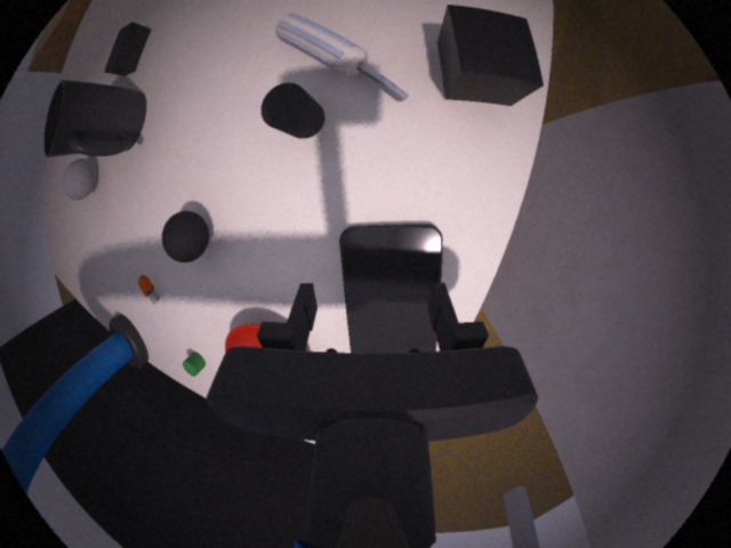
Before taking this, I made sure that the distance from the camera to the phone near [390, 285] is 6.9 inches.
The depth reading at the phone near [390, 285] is 6.9 inches.
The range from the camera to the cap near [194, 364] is 8.9 inches.
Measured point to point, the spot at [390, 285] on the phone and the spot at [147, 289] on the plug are 10.4 inches apart.
